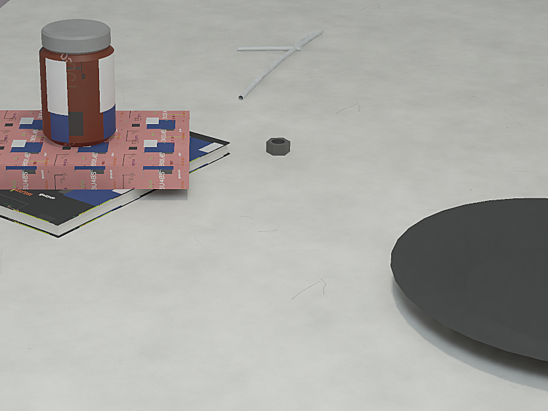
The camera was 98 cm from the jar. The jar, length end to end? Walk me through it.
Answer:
Distance from the camera = 98.0 cm (given)
Opposite edges: (75, 19), (79, 146)
Span in pixels = sqrt((79 - 75)**2 + (146 - 19)**2) = 127 px
Focal length ~ 1290 px
True span = distance from the camera * span in pixels / focal length = 98.0 * 127 / 1290 = 9.6 cm
